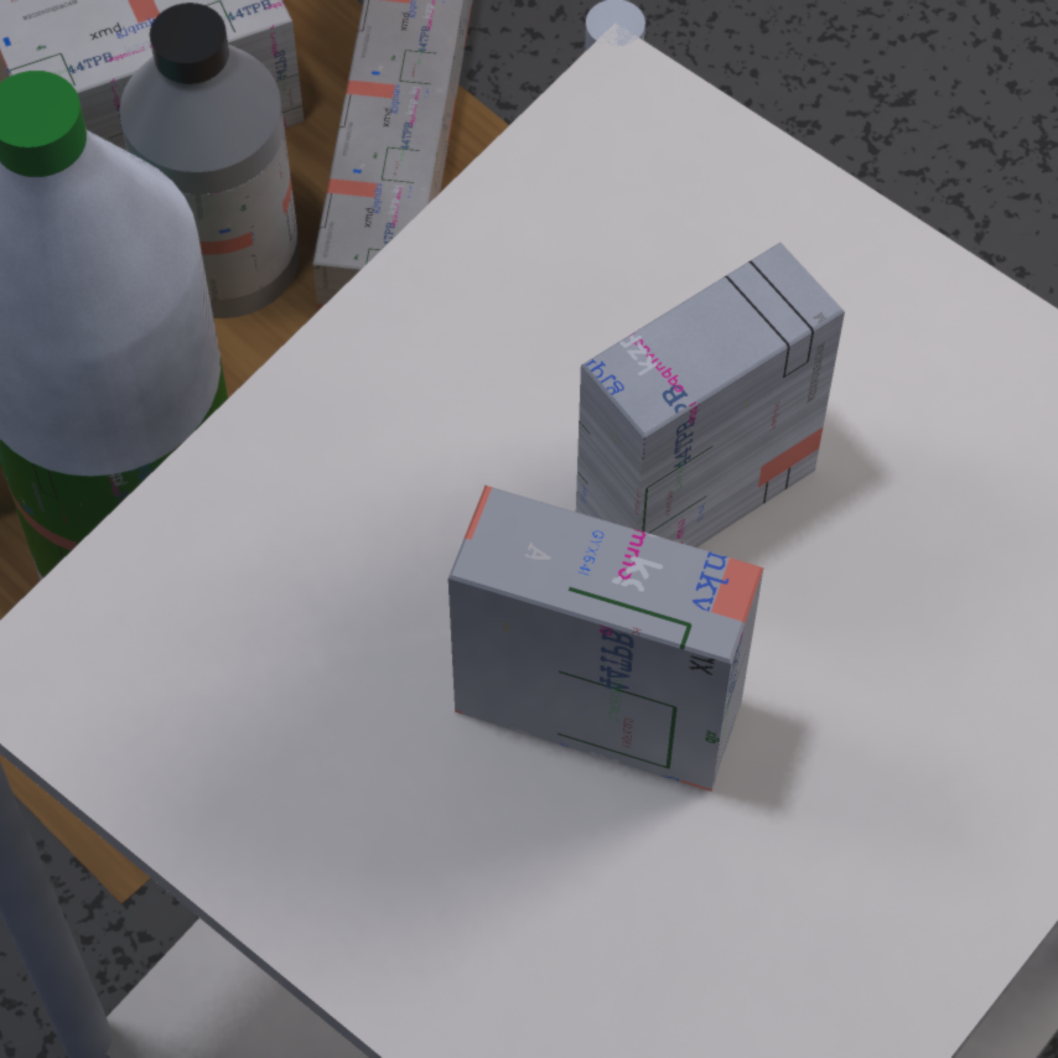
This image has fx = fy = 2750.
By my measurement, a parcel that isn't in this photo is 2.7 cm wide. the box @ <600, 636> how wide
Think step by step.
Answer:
Depth: about 69.4 cm
Edges: (449, 594), (743, 681)
Size in the image = sqrt((743 - 449)^2 + (681 - 594)^2) = 307 px
Real size = depth * size in the image / focal length = 69.4 * 307 / 2750 = 7.7 cm
